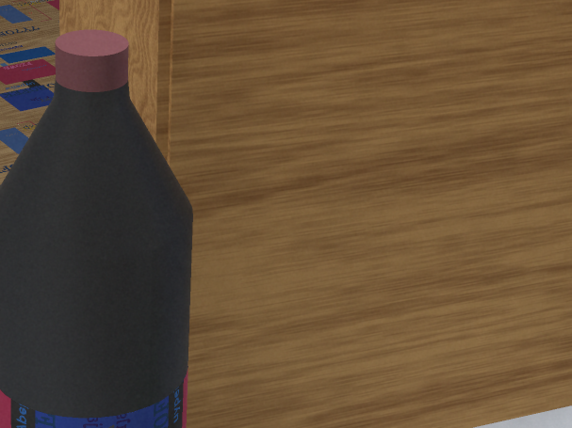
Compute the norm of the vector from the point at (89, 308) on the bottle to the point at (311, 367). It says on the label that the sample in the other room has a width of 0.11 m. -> Approximately 0.258 m
